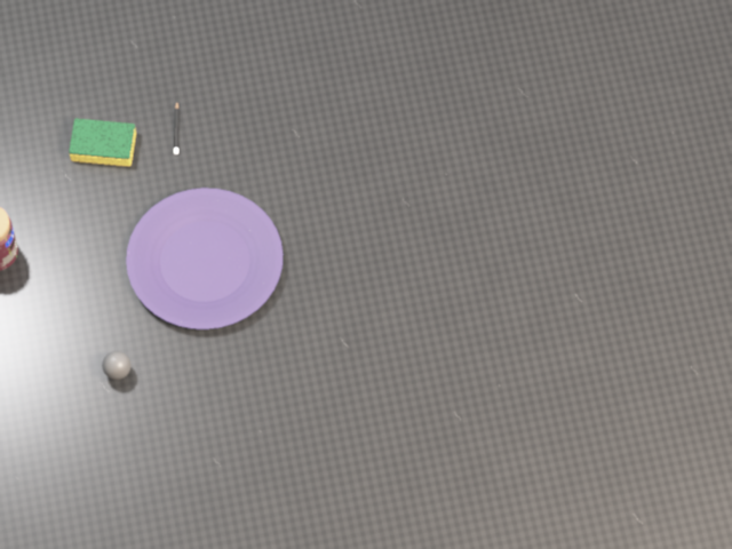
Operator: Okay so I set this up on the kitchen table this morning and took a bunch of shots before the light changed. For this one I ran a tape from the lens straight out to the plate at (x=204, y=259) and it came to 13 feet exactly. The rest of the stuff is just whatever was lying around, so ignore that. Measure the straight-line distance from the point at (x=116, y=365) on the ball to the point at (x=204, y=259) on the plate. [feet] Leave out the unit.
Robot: 0.8
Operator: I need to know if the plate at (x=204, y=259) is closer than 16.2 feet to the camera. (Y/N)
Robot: Y
